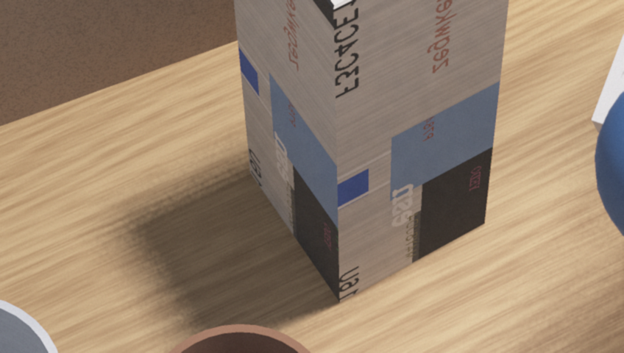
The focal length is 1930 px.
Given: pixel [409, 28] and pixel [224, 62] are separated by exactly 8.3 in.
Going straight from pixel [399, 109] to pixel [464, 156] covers 2.6 in.
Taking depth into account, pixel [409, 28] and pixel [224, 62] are 8.3 in apart.
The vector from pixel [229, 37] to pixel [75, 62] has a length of 2.8 in.
